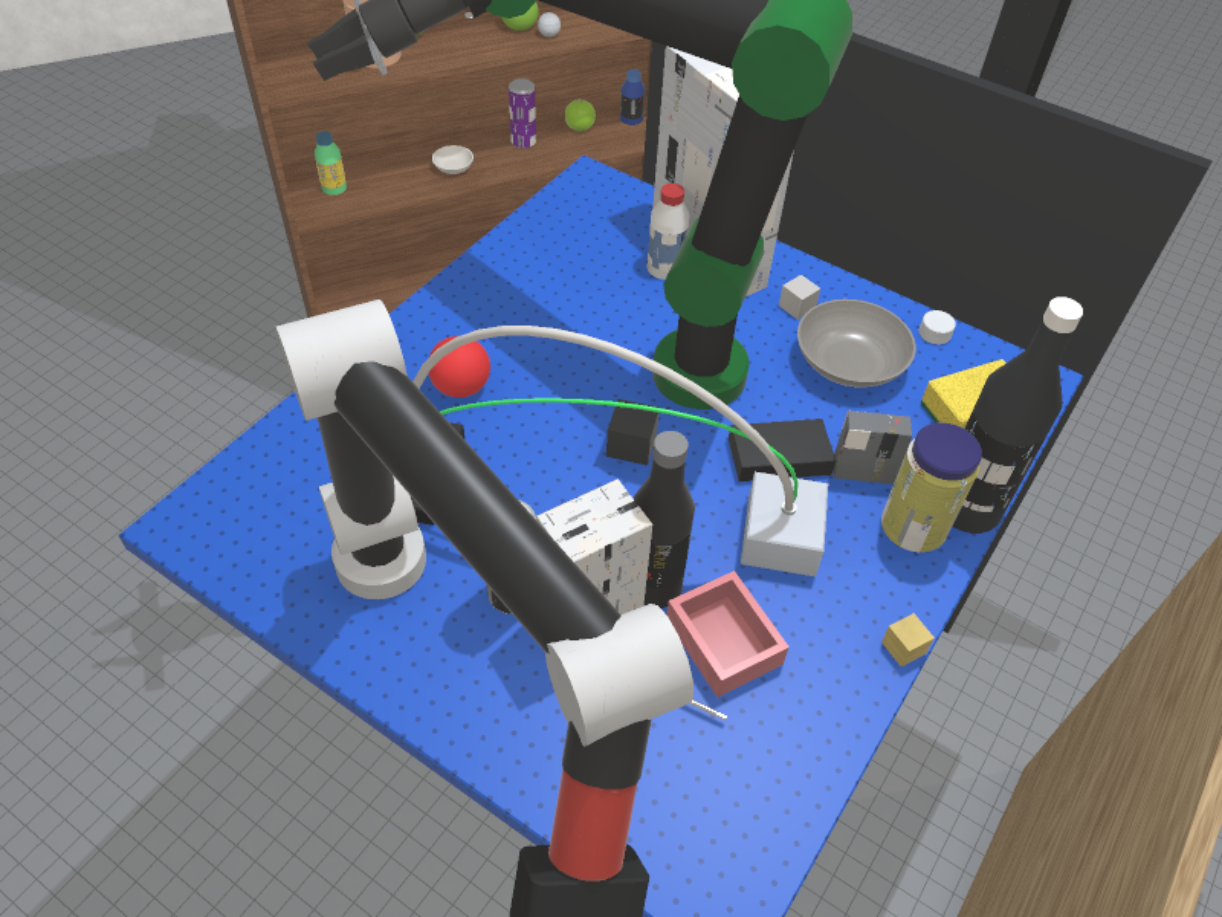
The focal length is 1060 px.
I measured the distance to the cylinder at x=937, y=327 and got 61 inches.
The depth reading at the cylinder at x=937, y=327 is 61 inches.
